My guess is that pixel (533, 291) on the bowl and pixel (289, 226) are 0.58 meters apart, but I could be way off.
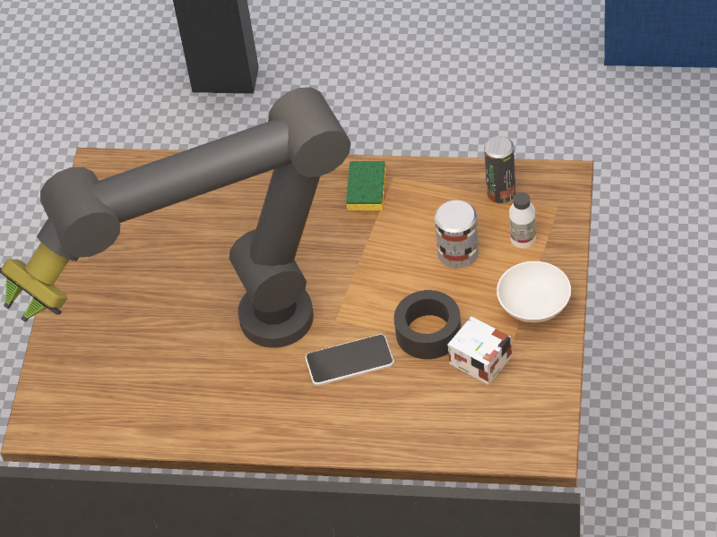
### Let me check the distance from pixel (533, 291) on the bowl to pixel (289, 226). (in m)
0.49 meters.

